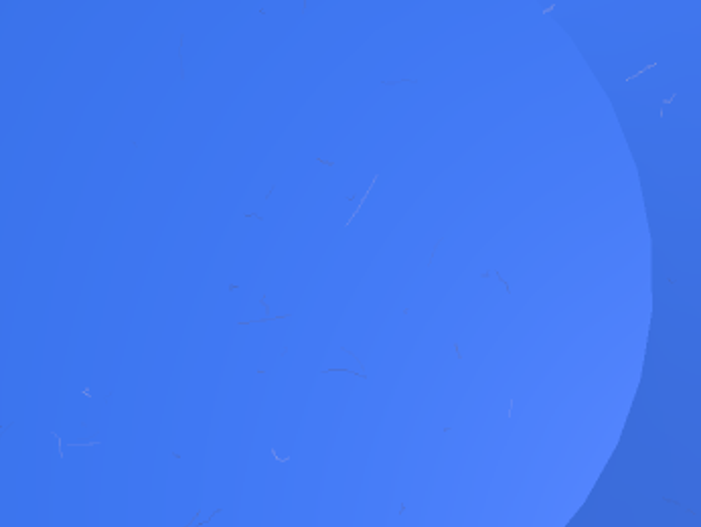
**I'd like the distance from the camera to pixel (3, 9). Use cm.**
Roughly 19.6cm.

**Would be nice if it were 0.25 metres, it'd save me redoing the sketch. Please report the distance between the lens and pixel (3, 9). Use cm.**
It's about 19.6cm away.

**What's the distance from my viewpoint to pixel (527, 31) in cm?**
Looks like 20.1cm.

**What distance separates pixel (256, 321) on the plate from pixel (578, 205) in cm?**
I'd say 6.2cm.

